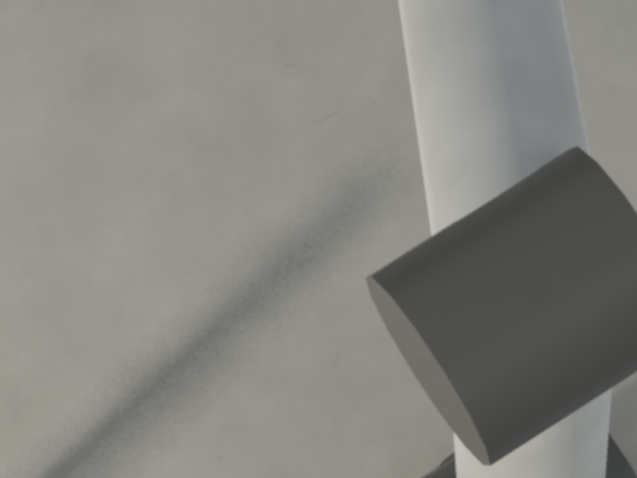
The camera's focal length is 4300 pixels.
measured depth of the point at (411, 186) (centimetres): 204
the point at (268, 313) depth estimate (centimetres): 203
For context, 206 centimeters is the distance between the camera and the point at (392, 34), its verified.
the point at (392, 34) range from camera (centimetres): 206
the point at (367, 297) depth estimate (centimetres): 203
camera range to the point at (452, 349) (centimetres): 152
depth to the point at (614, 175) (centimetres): 204
